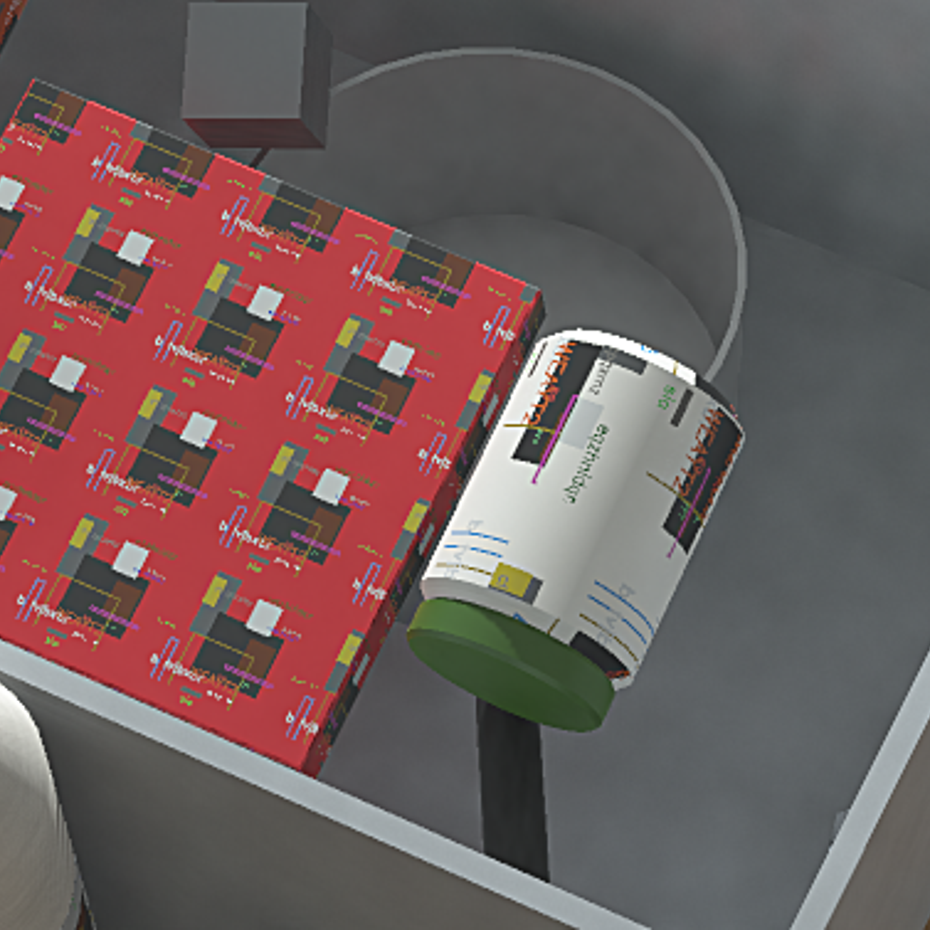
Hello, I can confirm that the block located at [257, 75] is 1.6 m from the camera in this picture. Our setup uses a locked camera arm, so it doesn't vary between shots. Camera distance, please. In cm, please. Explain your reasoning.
Distance ~ 160.0 cm (as stated)
There's nothing to calculate: the depth is 160.0 cm.
